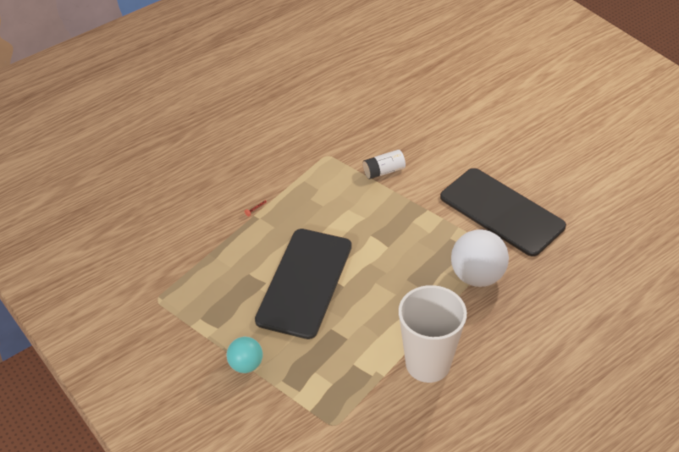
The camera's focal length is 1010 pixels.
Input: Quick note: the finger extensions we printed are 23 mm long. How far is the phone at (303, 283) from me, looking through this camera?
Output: about 1196 mm
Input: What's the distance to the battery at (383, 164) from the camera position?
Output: about 1310 mm
